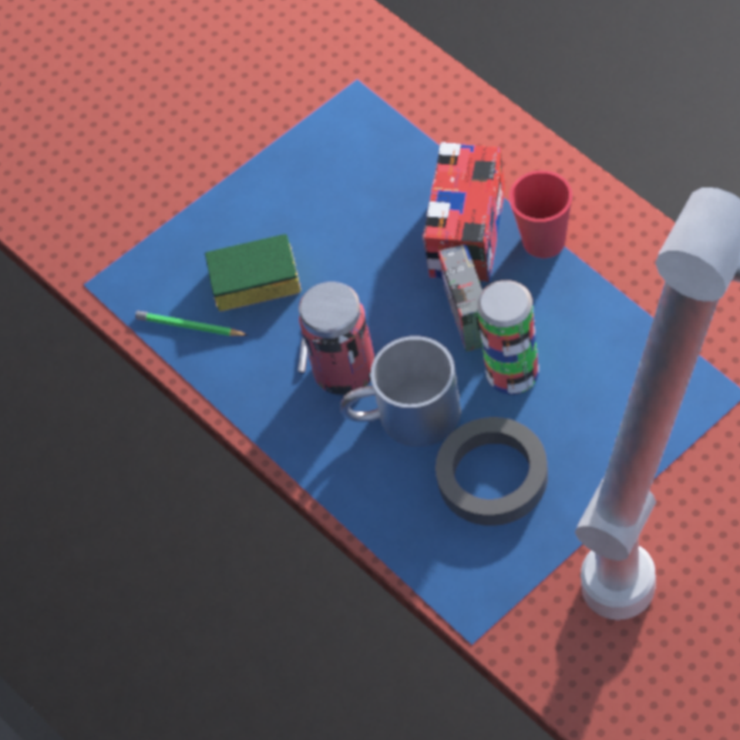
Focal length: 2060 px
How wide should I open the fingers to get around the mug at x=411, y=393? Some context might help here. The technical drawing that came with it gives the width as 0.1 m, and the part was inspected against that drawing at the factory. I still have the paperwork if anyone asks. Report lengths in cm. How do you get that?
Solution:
True size ≈ 10.0 cm (as stated)
No estimate is needed, so the answer is 10.0 cm.
